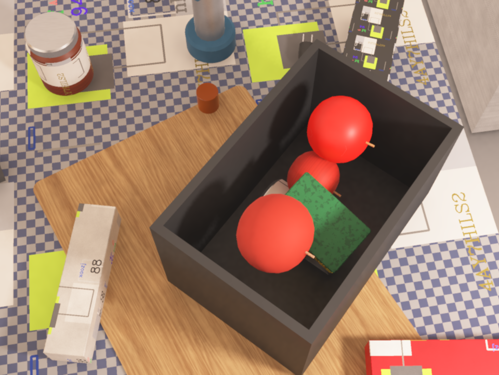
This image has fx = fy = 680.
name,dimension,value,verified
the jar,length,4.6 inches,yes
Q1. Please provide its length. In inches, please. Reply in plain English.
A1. Using the given value, 4.6 inches.

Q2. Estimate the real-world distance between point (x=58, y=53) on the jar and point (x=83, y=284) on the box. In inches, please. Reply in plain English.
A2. 12.1 inches

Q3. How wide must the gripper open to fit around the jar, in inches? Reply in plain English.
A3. 2.8 inches wide.

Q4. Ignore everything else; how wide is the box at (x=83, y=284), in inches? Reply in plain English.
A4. 2.2 inches

